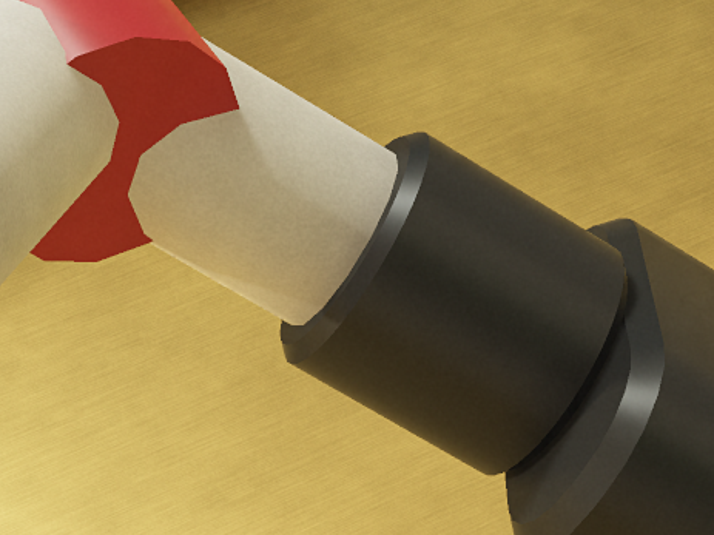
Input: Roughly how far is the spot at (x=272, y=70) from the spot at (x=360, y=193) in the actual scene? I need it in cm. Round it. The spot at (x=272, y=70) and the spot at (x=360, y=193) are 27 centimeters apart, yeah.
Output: 27 centimeters
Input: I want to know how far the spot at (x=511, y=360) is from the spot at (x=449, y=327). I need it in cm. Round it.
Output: about 1 centimeter
